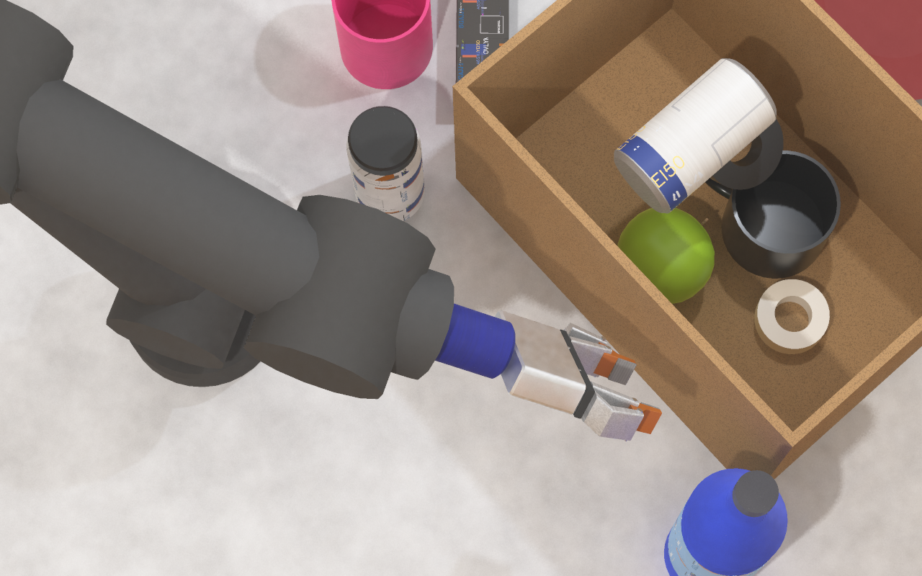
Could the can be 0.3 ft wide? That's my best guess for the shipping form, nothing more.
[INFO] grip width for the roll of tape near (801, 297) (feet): 0.2
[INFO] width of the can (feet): 0.2
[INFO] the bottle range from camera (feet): 4.7
